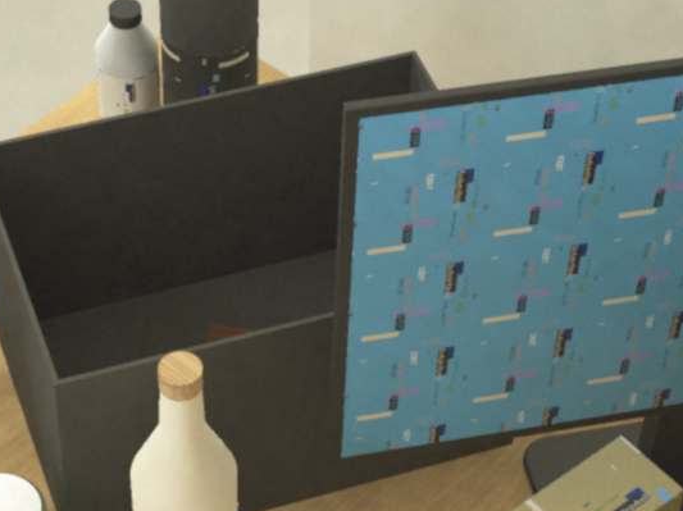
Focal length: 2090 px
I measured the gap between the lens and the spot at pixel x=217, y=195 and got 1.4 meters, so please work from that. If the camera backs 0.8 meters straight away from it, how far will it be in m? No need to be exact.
2.2 meters
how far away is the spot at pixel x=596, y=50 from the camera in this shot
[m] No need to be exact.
~1.6 meters
